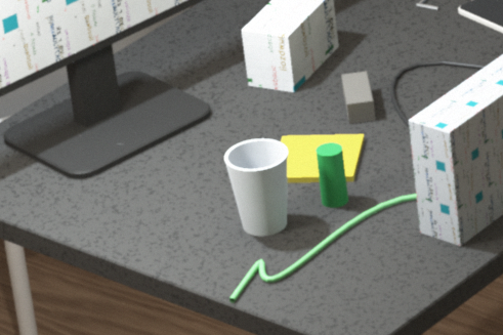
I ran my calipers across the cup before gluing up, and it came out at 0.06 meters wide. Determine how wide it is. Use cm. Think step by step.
Actual size = 6.0 cm (from the question)
Answer: 6.0 cm
